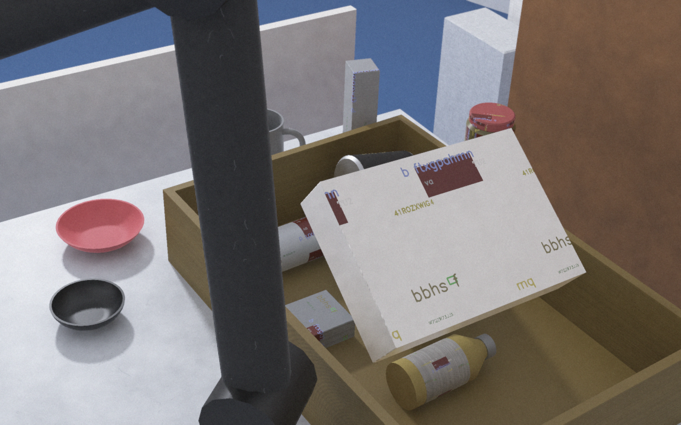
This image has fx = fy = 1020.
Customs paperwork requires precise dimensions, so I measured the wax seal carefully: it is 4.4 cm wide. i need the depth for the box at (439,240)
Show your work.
Real size: about 20.8 cm
Endpoints: (410, 156), (477, 321)
Size in pixels = sqrt((477 - 410)^2 + (321 - 156)^2) = 178 px
Depth = focal length * real size / size in pixels = 1020 * 20.8 / 178 = 119.2 cm
